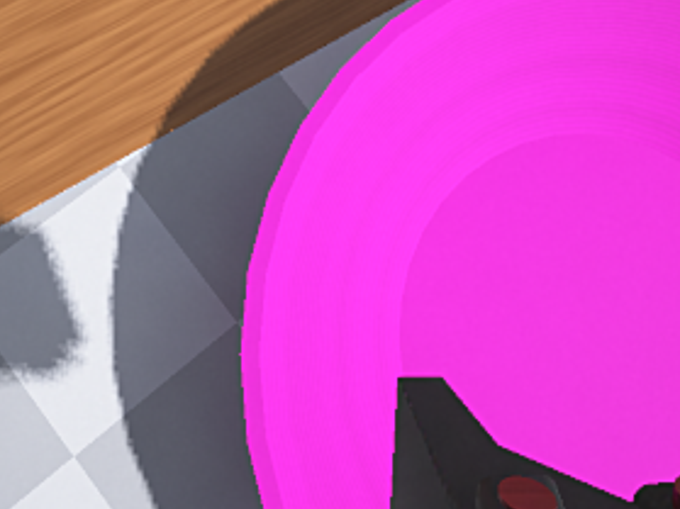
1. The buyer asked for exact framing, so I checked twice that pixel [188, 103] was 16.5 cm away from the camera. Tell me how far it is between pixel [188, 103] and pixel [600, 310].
11.2 cm
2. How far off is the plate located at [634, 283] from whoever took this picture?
18.8 cm
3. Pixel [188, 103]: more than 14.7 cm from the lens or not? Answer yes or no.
yes
